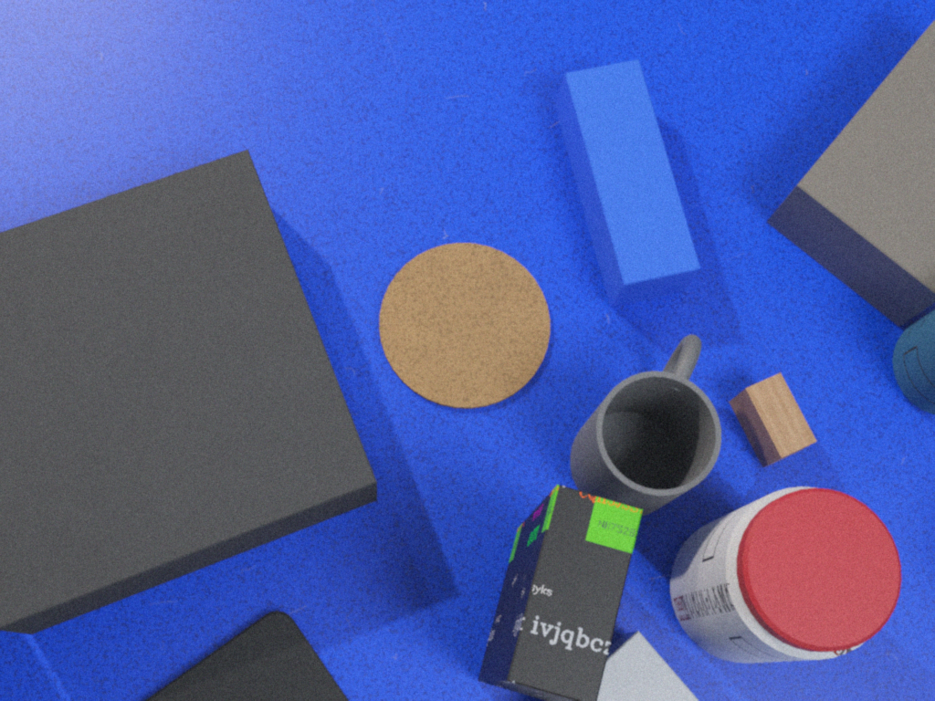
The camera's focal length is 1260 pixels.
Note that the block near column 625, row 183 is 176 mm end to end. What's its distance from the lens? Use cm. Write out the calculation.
Actual span: about 17.6 cm, as given
Edge pixels: (594, 68), (658, 296)
Apparent span = sqrt((658 - 594)^2 + (296 - 68)^2) = 237 px
Depth = focal length * actual span / apparent span = 1260 * 17.6 / 237 = 93.6 cm
